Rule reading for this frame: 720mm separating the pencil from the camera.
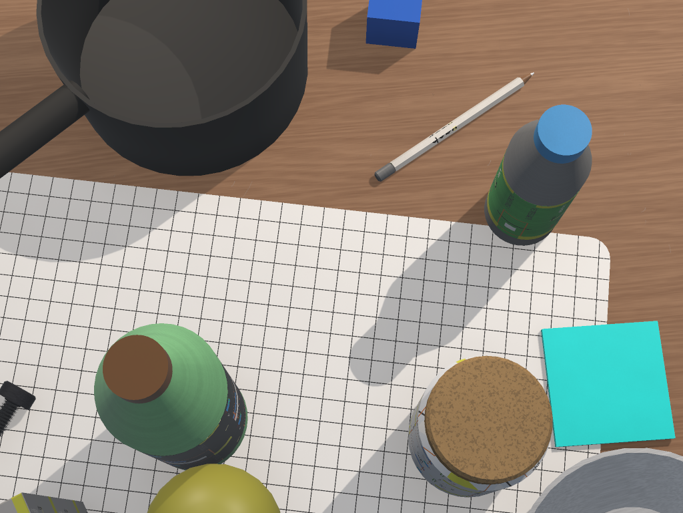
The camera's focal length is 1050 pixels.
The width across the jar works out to 73mm.
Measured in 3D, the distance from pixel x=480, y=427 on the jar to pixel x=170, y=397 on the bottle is 168mm.
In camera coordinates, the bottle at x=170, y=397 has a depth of 497mm.
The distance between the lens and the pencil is 720mm.
